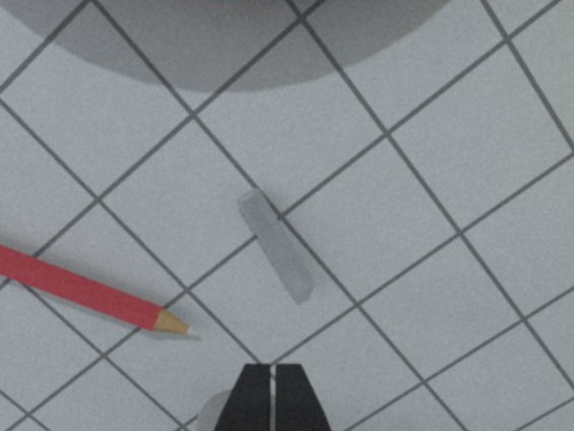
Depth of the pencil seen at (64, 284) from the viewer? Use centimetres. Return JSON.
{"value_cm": 13.5}

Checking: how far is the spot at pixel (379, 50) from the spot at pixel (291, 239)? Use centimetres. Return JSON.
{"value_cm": 6.2}

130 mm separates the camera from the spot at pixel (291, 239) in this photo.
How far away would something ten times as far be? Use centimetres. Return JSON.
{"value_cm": 130}

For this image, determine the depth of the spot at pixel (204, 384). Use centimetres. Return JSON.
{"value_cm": 14.5}

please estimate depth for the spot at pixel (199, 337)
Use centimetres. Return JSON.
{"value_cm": 14}

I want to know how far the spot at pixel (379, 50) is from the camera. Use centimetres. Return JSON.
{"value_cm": 11.4}

